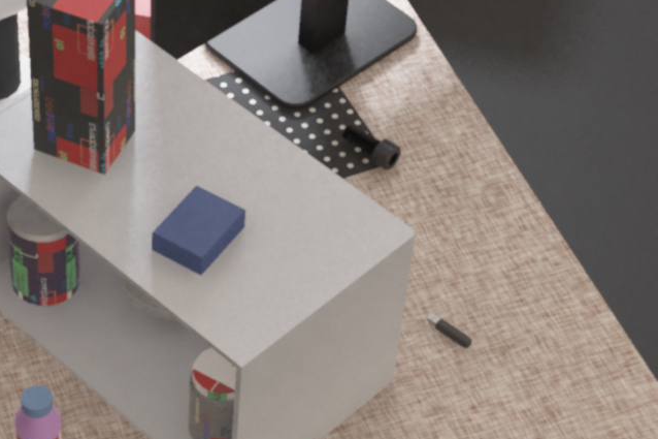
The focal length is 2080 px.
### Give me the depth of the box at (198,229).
About 1.95 metres

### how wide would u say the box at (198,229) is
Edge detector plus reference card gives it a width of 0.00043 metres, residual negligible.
Roughly 0.08 metres. The 0.00043 metres figure must have the wrong number or unit.

